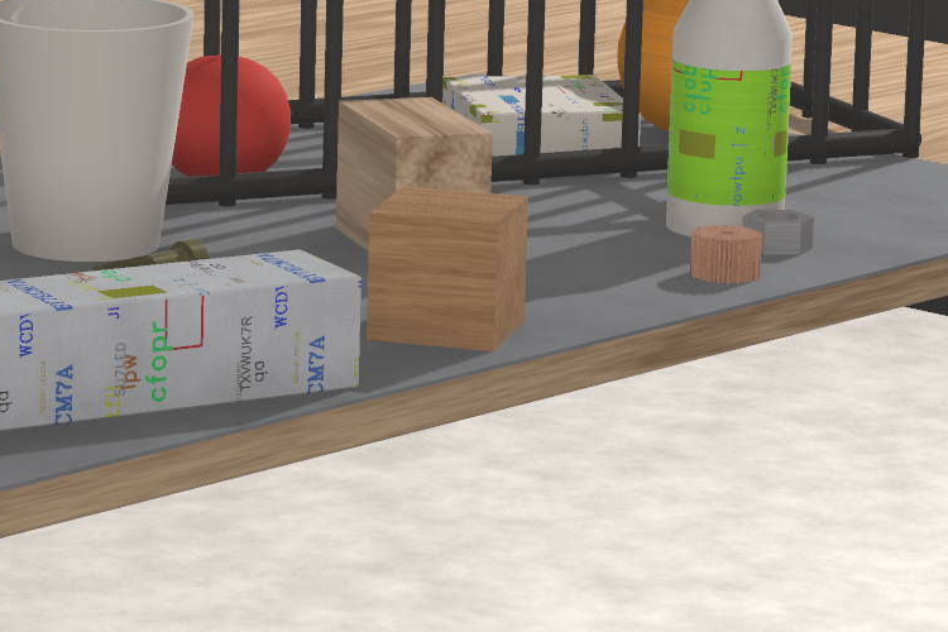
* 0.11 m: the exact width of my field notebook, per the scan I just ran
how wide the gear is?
The width of the gear is 0.03 m.
